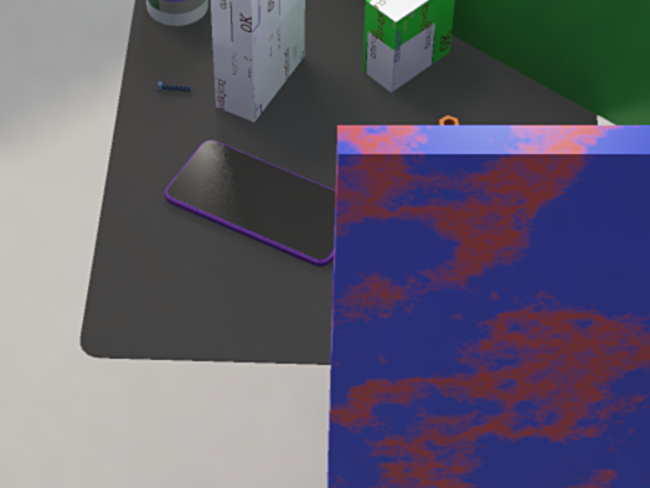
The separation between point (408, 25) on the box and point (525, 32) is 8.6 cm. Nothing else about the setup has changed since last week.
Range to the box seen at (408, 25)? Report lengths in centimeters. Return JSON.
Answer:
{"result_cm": 112.8}
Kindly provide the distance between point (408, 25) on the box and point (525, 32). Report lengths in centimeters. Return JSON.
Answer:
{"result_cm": 8.6}
